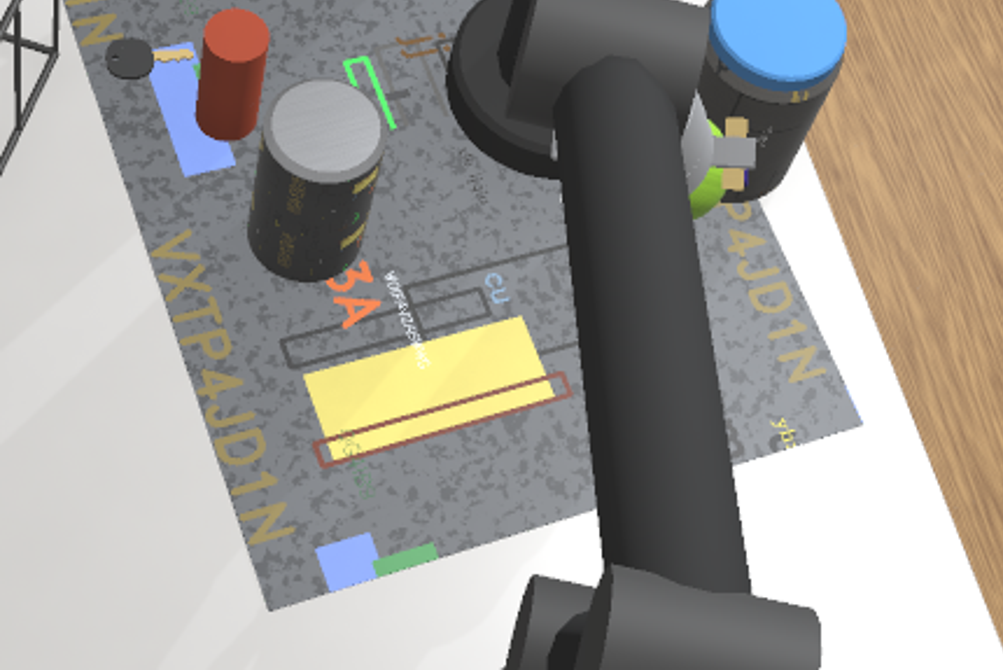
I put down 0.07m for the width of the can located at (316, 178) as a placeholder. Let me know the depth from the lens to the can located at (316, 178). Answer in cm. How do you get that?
Actual size ≈ 6.3 cm
Edge pixels: (256, 169), (373, 192)
Size in pixels = √((373 - 256)² + (192 - 169)²) = 119 px
Focal length ≈ 2310 px
Depth = focal length × actual size / size in pixels = 2310 × 6.3 / 119 = 122.3 cm
